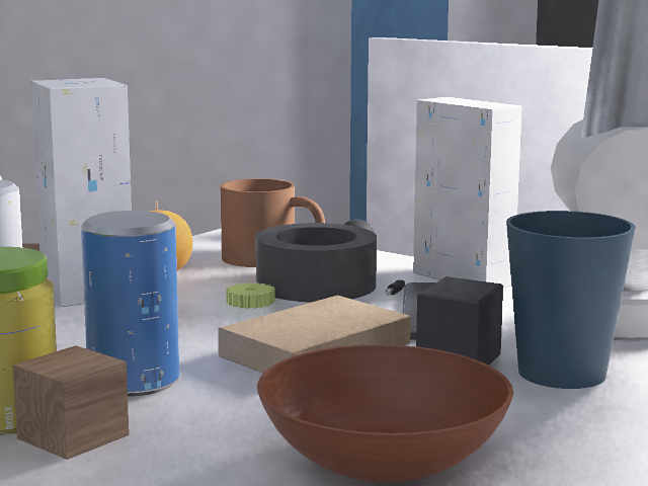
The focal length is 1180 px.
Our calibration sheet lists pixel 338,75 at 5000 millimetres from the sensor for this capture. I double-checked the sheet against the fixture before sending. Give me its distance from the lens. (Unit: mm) 5000
